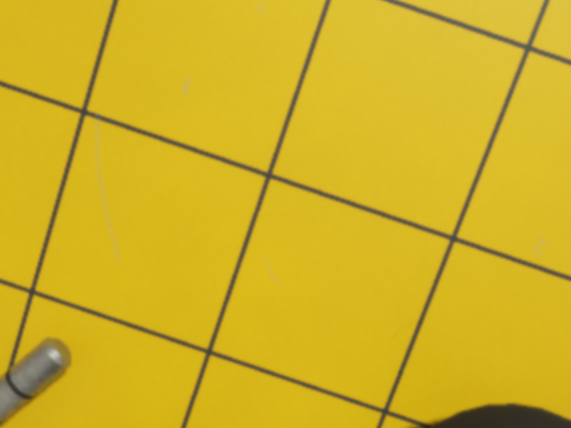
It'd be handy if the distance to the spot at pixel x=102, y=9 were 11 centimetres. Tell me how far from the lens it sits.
Around 11.9 centimetres.
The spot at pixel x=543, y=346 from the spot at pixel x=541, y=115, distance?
About 3.9 centimetres.
